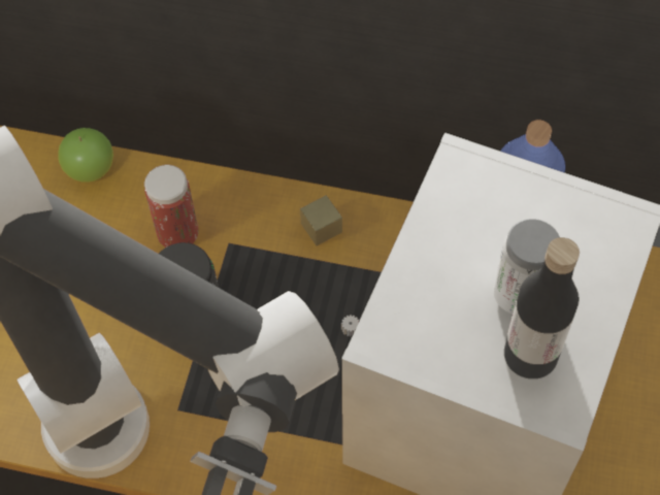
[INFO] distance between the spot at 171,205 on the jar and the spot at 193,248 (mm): 75
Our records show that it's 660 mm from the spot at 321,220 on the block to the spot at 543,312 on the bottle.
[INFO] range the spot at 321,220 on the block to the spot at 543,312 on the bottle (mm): 660
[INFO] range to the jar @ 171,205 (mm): 1777
